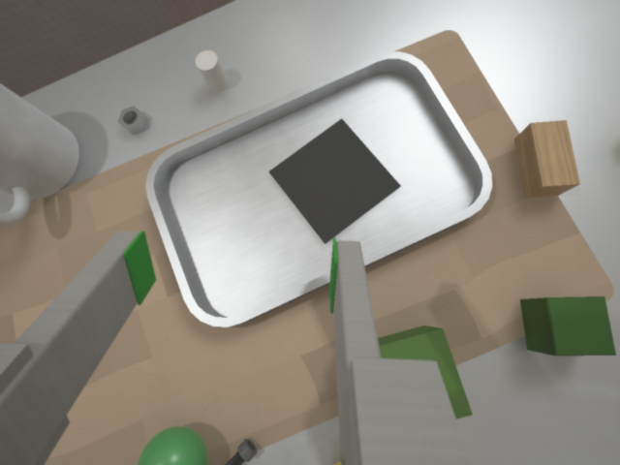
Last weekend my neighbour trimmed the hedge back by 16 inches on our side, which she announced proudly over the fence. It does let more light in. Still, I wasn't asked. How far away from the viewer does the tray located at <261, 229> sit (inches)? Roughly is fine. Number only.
11
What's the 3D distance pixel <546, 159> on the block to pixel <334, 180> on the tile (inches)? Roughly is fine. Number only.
6
